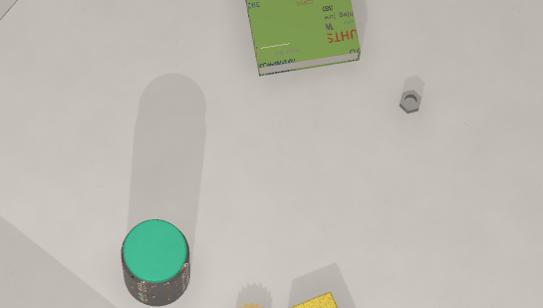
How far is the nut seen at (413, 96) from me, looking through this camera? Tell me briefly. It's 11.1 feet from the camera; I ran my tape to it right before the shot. Based on your figure, 11.1 feet.
